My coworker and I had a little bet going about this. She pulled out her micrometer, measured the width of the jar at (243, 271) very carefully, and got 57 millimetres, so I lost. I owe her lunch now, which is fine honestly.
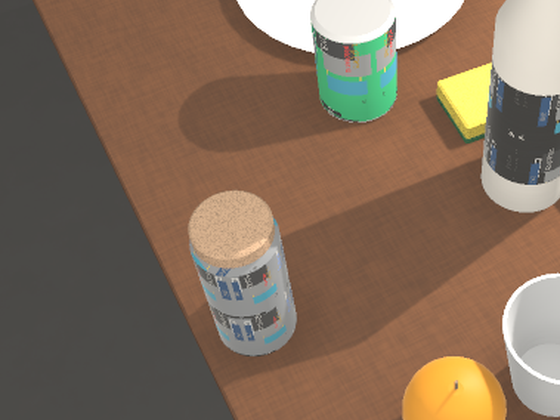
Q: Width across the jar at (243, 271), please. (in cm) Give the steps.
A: Real size = 5.7 cm (given)
Answer: 5.7 cm
